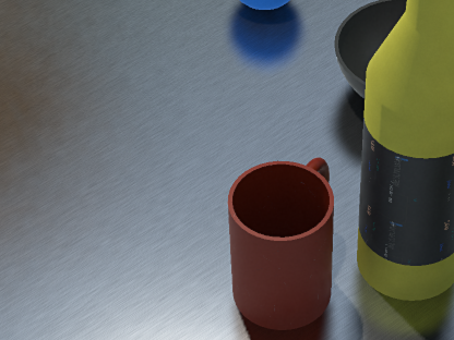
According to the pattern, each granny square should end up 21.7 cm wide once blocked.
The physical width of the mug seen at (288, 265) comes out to 6.9 cm.
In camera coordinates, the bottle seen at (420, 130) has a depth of 84.8 cm.
